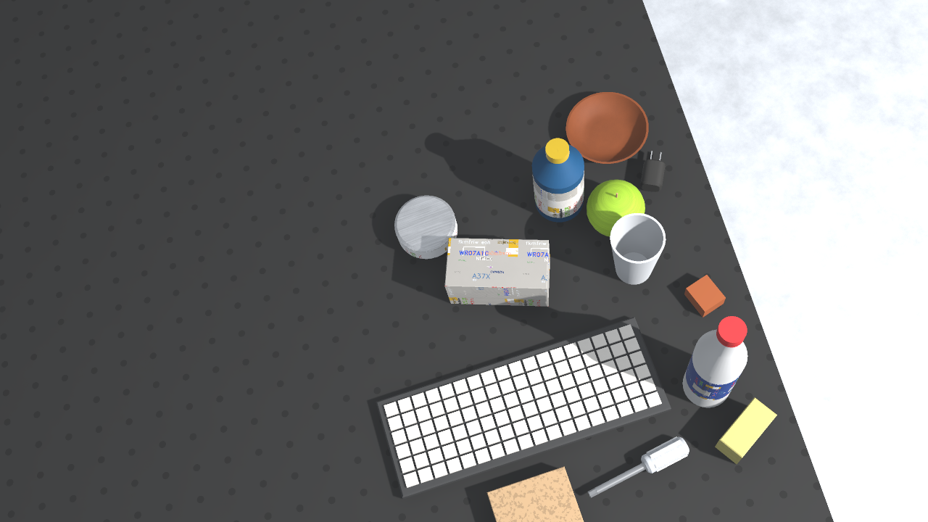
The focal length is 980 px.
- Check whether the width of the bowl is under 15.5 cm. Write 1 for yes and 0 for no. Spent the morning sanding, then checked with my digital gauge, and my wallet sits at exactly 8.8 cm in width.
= 1
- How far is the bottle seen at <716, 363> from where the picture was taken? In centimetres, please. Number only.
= 110.6
